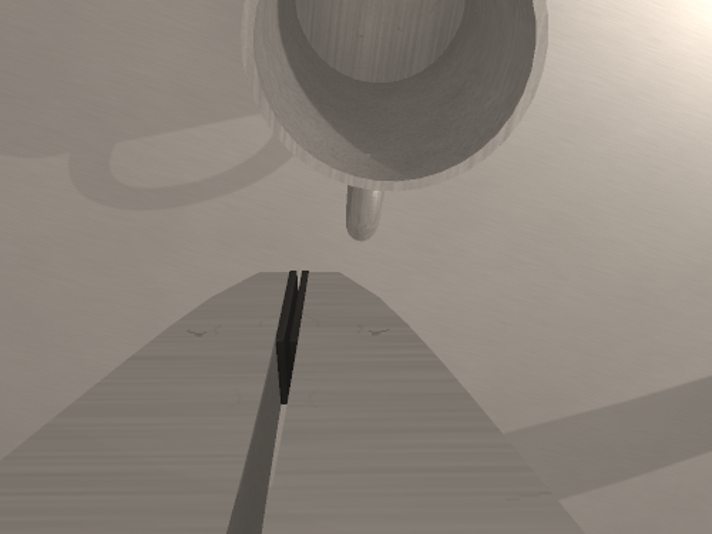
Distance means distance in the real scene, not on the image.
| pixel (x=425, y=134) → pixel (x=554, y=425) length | 24 centimetres. |
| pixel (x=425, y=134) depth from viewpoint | 19 centimetres. |
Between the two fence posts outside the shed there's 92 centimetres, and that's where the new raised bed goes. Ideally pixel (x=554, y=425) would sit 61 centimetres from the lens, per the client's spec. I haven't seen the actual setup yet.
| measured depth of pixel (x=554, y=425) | 36 centimetres. |
